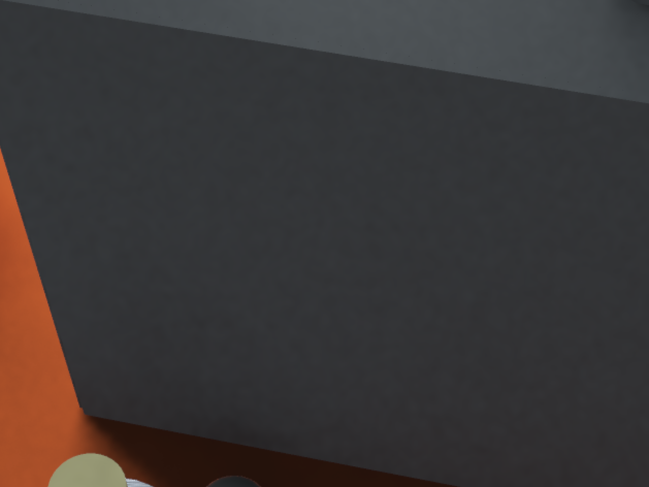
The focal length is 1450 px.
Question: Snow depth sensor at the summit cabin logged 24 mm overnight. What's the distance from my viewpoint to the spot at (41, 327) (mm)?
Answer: 830 mm from the camera.

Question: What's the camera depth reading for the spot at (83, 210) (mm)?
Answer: Approximately 631 mm.

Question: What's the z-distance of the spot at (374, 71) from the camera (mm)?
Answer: That's 517 mm.

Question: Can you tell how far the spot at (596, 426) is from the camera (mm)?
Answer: It's roughly 688 mm from the lens.

